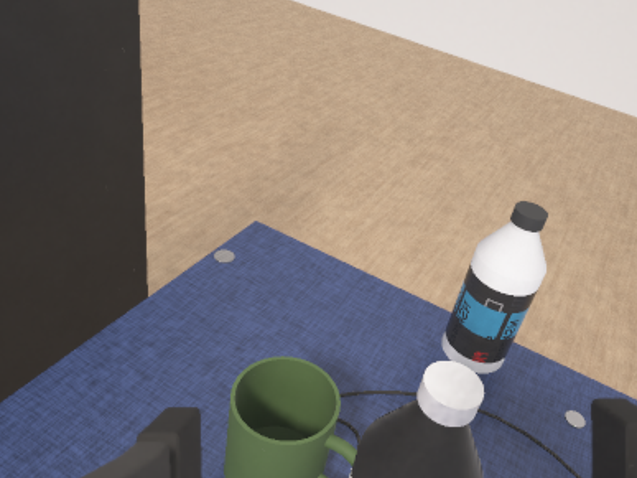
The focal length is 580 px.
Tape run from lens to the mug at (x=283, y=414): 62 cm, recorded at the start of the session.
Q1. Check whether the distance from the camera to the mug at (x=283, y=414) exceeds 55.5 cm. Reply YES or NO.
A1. YES

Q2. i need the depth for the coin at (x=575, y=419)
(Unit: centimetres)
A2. about 69.8 cm

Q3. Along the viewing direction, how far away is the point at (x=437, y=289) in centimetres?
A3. about 280.2 cm

